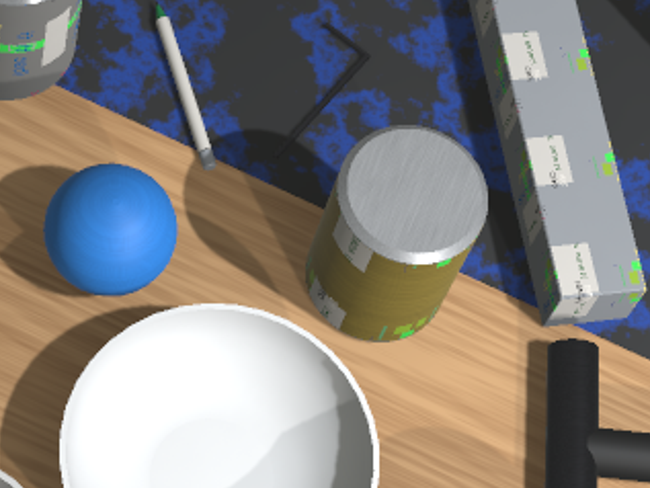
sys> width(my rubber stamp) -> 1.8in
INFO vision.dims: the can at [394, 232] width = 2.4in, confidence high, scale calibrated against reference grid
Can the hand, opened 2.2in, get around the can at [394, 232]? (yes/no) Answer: No.
